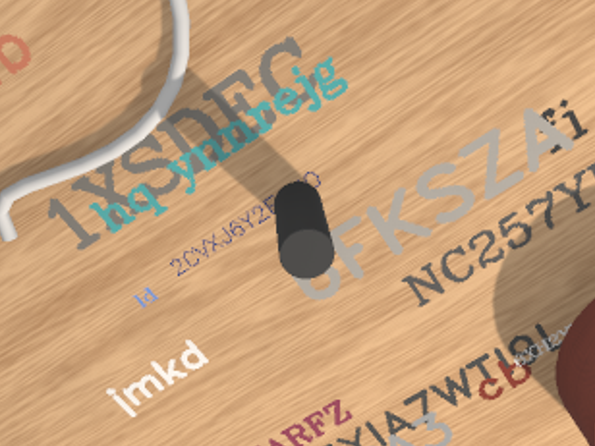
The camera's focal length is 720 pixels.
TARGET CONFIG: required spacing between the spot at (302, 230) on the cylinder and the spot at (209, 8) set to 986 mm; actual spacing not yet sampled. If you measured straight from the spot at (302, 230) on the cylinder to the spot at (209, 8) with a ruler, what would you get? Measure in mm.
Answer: 100
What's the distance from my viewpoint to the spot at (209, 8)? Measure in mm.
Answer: 296
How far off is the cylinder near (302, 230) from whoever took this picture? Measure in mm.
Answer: 278
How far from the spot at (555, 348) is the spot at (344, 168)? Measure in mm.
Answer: 153
